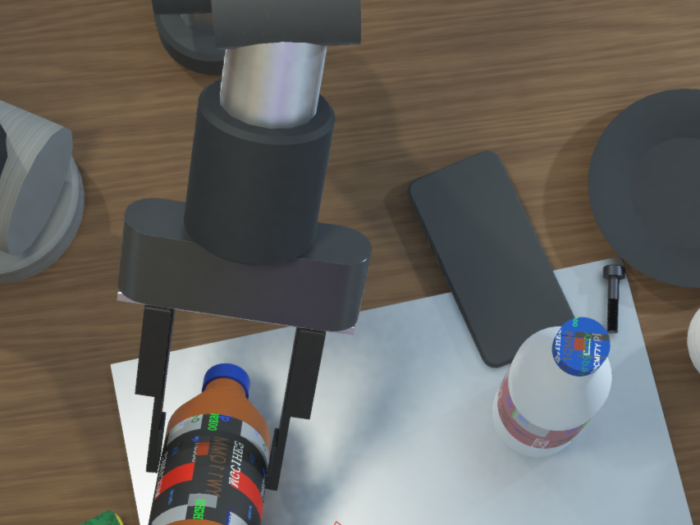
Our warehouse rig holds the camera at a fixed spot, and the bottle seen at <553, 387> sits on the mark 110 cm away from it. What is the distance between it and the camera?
110 cm
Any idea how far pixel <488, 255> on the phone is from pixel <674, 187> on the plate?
15.6 cm
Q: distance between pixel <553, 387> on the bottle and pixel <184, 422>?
24.4 cm
